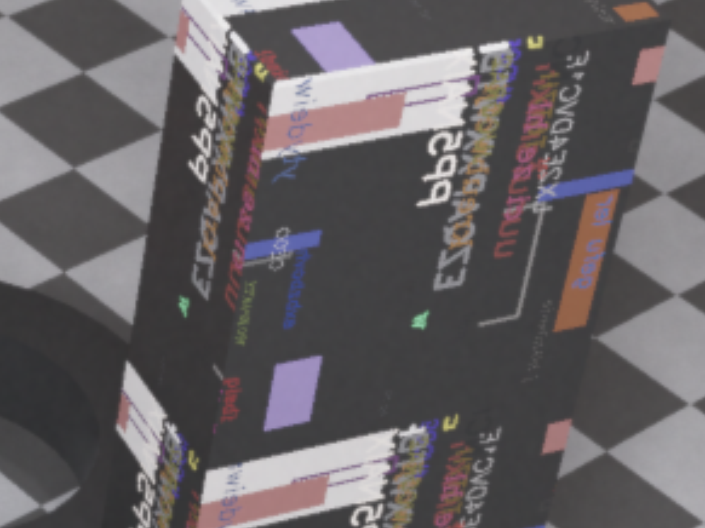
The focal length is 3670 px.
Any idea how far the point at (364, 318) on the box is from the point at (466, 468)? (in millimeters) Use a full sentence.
The distance from the point at (364, 318) on the box to the point at (466, 468) is 57mm.
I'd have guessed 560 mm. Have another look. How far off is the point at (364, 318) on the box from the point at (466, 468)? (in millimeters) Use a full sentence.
A string stretched from the point at (364, 318) on the box to the point at (466, 468) would measure 57mm.
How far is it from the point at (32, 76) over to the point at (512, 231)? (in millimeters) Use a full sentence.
From the point at (32, 76) to the point at (512, 231) it is 287mm.
